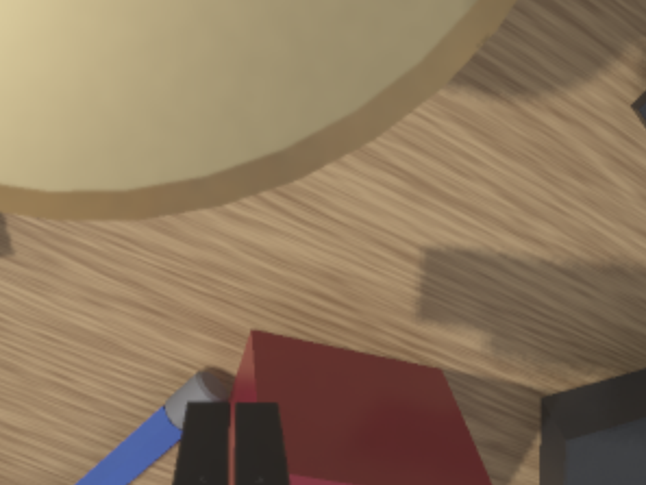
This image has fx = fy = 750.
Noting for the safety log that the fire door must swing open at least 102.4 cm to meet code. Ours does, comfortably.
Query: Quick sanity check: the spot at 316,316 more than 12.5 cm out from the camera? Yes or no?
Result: yes
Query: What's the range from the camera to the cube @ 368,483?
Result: 14.3 cm
